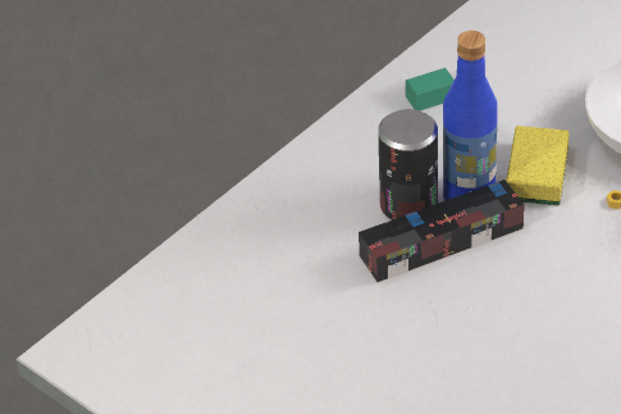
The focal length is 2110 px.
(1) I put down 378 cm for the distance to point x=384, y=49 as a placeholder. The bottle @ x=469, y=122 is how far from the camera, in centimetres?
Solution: About 230 cm.
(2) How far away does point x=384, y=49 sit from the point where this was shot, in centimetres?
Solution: About 395 cm.
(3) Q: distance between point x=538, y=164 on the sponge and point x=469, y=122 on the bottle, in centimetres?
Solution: About 14 cm.
